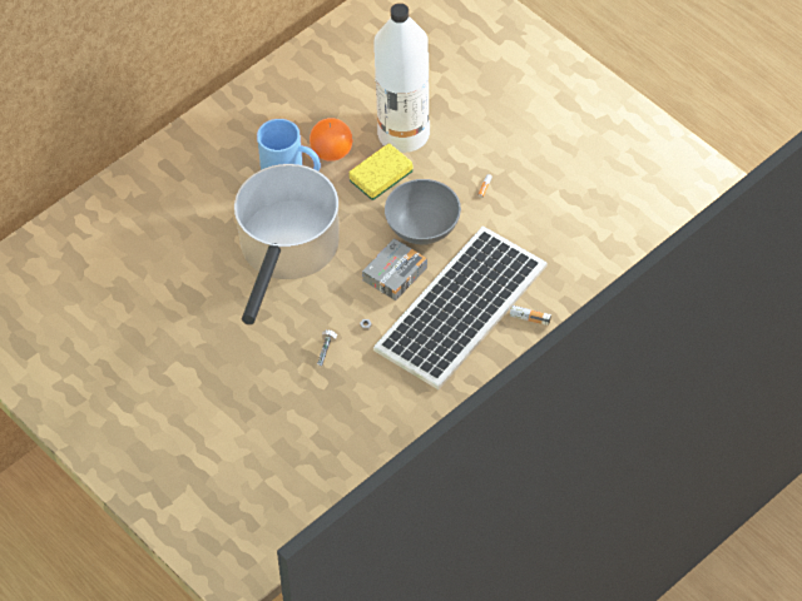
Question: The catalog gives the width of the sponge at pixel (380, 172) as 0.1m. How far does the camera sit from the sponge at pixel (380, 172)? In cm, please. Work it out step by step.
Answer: Physical size ≈ 10.0 cm (given)
Opposite edges: (370, 156), (392, 187)
Apparent size = √((392 - 370)² + (187 - 156)²) = 38 px
Focal length ≈ 2460 px
Distance = focal length × physical size / apparent size = 2460 × 10.0 / 38 = 647.4 cm
